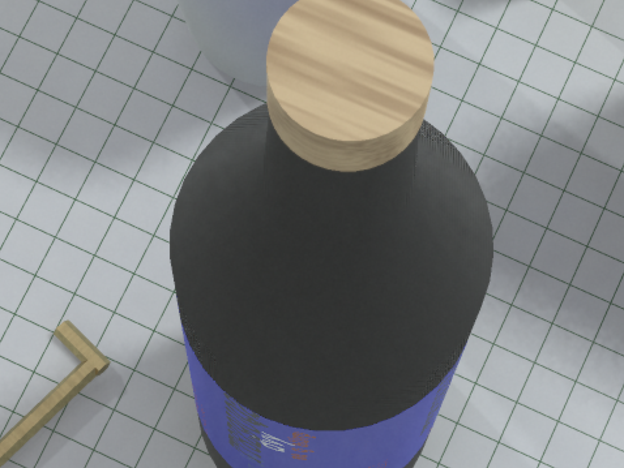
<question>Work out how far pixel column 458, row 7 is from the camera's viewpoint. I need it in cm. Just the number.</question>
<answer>68.4</answer>
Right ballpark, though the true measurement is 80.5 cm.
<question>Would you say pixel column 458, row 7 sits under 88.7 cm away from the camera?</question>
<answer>yes</answer>
